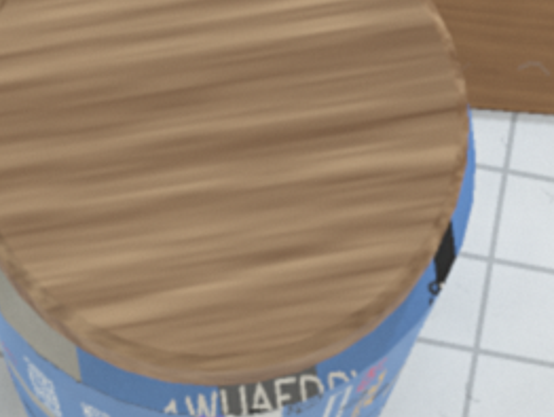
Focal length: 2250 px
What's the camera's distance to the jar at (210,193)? It's roughly 329 millimeters from the lens.
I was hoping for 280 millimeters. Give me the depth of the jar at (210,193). Close to 329 millimeters.
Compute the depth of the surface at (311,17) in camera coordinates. The camera is 337 millimeters from the surface at (311,17).
